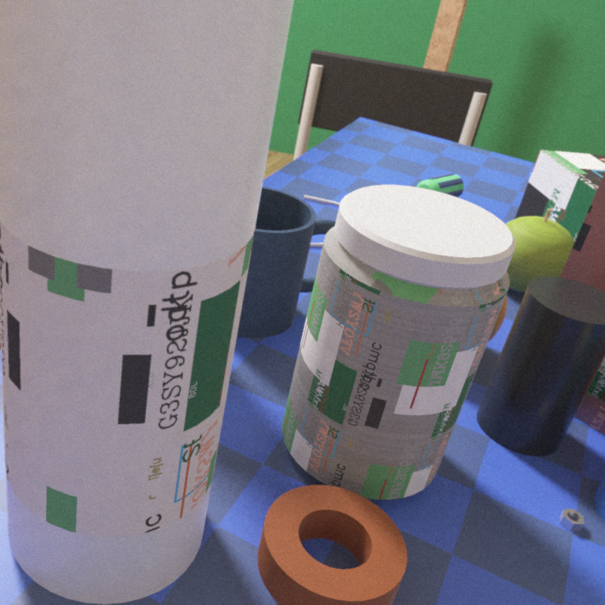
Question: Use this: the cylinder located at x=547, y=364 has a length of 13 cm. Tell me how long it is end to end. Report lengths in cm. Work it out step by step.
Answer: True span ≈ 13.0 cm (your figure)
Answer: 13.0 cm
